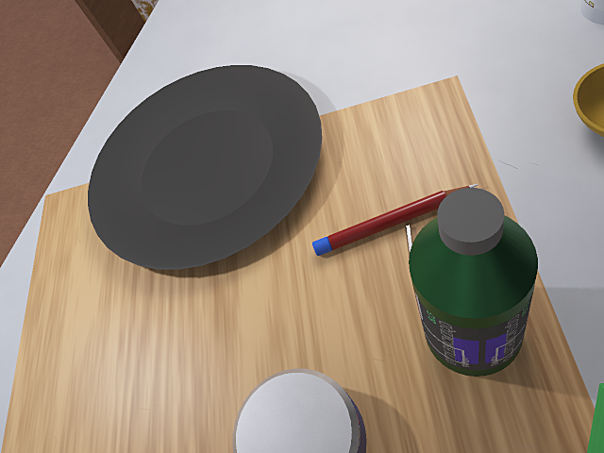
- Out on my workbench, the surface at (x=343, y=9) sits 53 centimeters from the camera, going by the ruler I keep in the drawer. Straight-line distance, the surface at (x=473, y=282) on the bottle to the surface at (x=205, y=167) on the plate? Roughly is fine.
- approx. 29 centimeters
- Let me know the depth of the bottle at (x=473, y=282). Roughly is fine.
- approx. 24 centimeters
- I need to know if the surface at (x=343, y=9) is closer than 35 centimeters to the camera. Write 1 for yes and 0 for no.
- 0
